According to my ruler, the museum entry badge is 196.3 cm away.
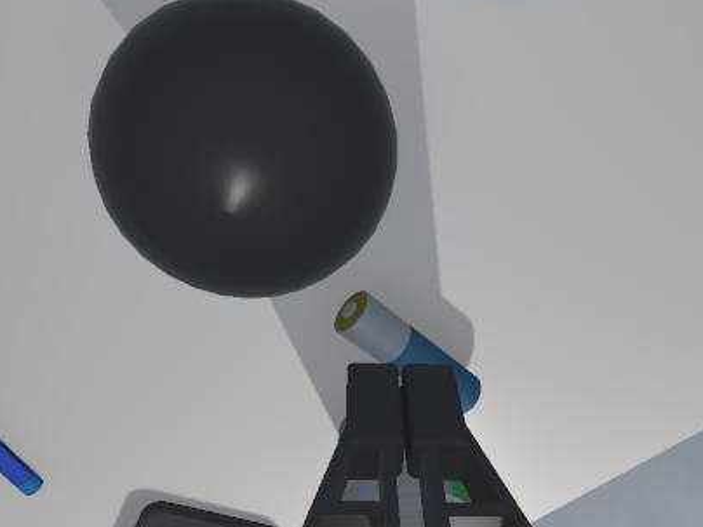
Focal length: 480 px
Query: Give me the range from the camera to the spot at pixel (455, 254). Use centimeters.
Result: 17.5
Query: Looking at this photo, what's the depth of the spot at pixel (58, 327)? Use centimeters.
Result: 18.7
